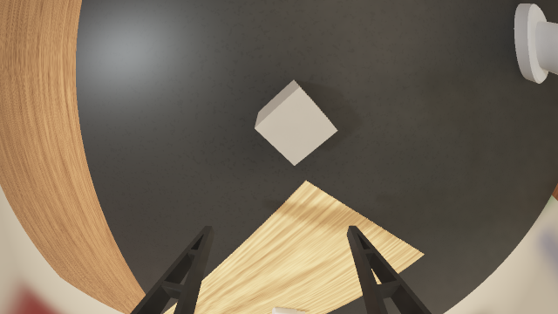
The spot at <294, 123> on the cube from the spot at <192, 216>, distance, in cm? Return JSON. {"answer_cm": 12.4}
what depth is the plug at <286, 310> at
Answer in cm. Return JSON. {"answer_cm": 25}
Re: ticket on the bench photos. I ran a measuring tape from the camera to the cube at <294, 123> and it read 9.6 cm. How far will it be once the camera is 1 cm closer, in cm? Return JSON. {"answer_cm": 8.6}
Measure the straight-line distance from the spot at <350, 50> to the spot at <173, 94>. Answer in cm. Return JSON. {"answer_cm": 11}
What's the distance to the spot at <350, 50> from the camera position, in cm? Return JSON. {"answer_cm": 10.5}
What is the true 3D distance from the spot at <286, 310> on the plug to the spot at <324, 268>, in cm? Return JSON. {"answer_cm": 12.3}
